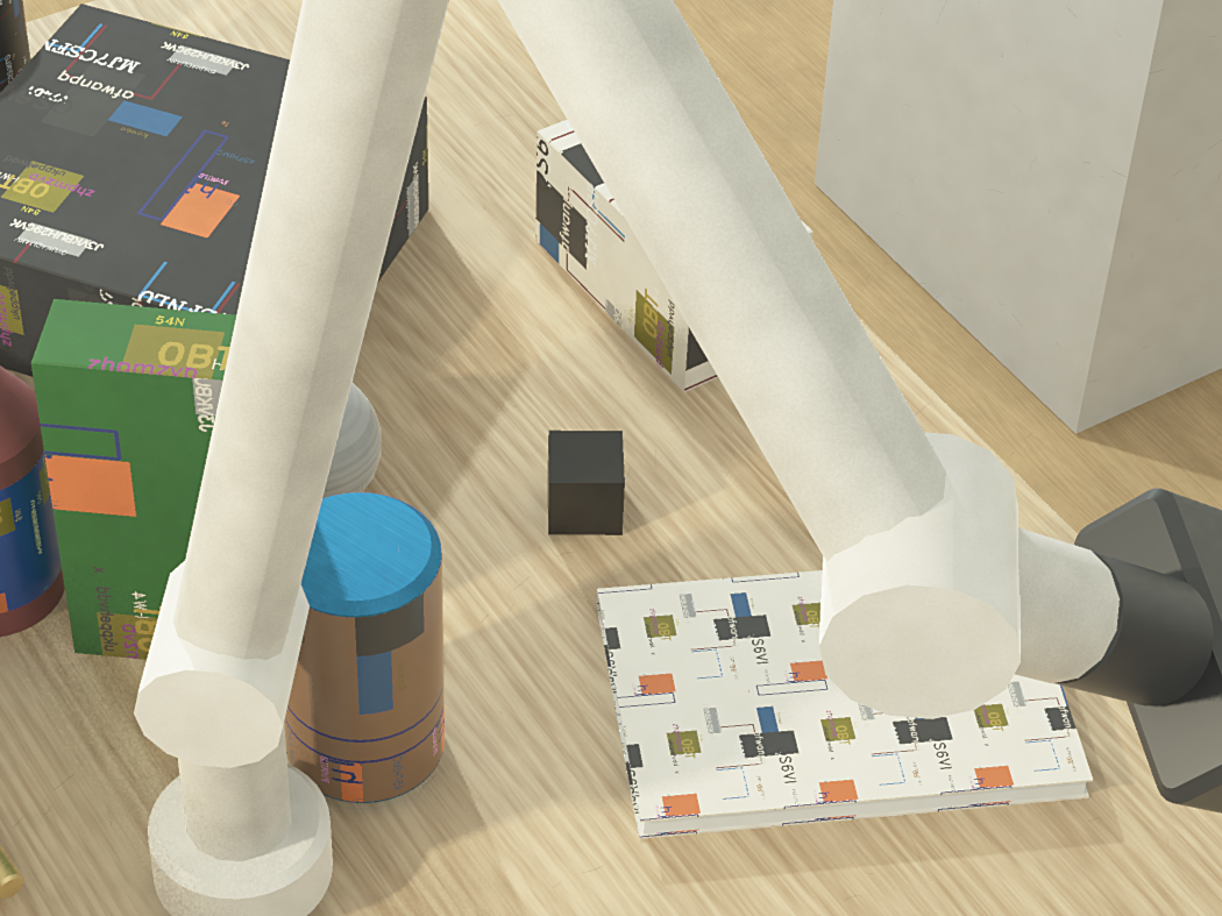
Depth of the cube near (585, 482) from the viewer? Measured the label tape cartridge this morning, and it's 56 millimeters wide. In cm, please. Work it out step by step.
Actual size ≈ 3.4 cm
Edges: (547, 483), (624, 483)
Size in the image = 624 − 547 = 77 px
Focal length ≈ 2880 px
Distance from the camera = focal length × actual size / size in the image = 2880 × 3.4 / 77 = 127.2 cm
